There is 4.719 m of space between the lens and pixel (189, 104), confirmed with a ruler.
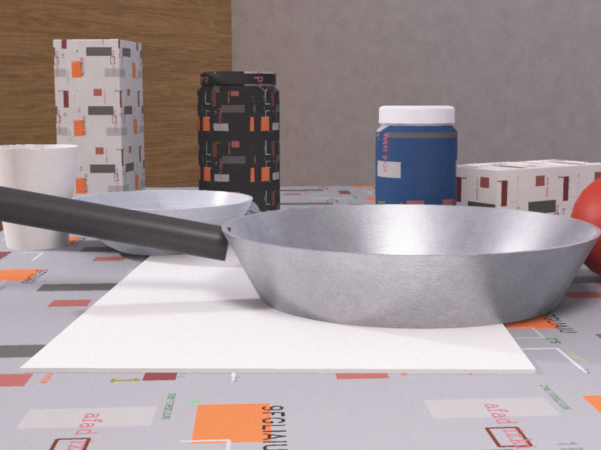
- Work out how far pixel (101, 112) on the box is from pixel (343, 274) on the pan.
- 0.483 m
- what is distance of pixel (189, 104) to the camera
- 4.719 m
